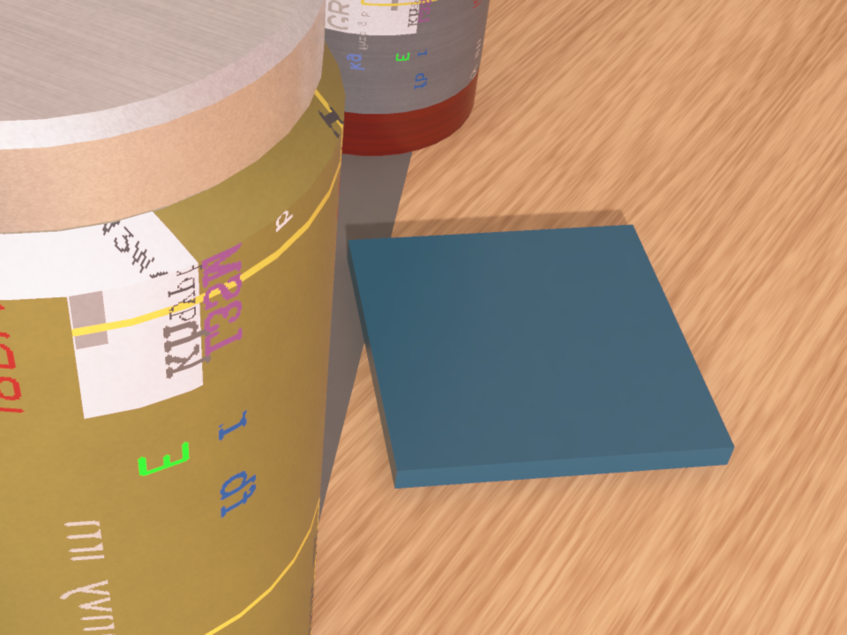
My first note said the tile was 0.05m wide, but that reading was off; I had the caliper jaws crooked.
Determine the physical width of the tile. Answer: Approximately 0.08m
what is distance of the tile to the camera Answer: Approximately 0.3m
